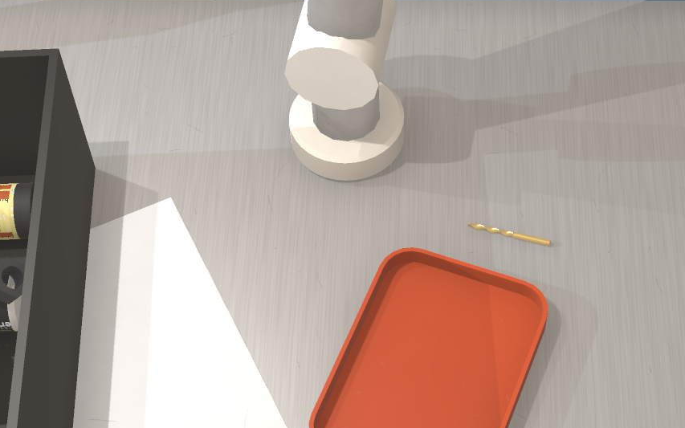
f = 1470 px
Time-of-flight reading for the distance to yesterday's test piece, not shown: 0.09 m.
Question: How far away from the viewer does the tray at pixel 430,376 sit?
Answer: about 1.25 m

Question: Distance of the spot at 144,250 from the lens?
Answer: about 1.34 m

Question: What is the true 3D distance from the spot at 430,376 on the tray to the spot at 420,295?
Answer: about 0.08 m

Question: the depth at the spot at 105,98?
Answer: about 1.45 m

